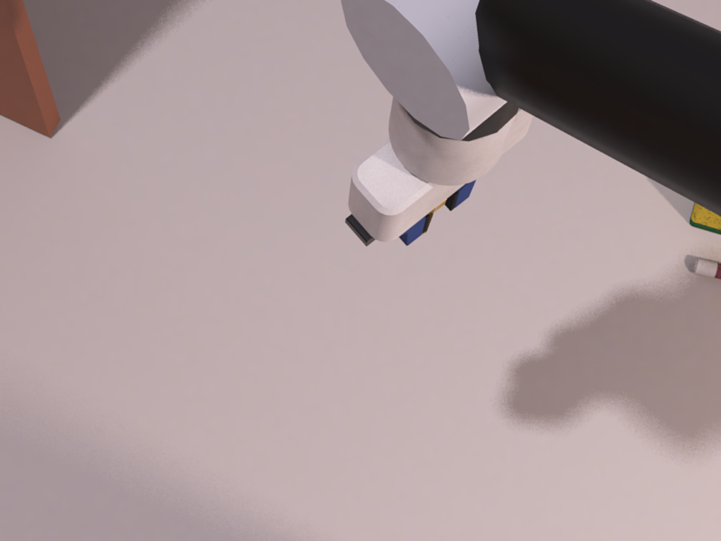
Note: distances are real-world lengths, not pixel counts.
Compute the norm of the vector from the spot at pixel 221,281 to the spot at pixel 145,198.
7.5 cm.
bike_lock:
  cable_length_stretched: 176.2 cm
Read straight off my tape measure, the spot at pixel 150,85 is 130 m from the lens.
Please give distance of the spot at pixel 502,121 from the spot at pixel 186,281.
49.5 cm.
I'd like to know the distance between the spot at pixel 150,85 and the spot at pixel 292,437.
25.5 cm.
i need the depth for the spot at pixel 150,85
130 m can't be right. It looks like about 126 cm.
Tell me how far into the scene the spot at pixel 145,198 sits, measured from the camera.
123.2 cm.
